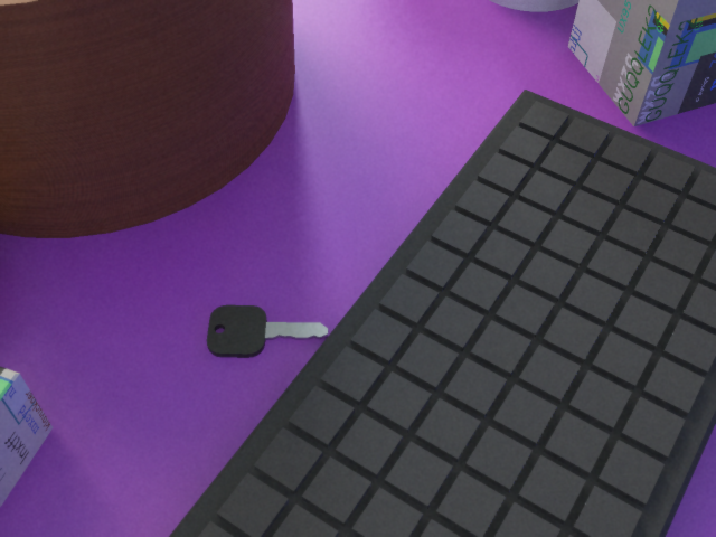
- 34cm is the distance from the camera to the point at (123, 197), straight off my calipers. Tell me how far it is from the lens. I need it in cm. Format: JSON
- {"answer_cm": 34}
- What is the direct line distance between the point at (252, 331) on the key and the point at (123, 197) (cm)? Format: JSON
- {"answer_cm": 7.6}
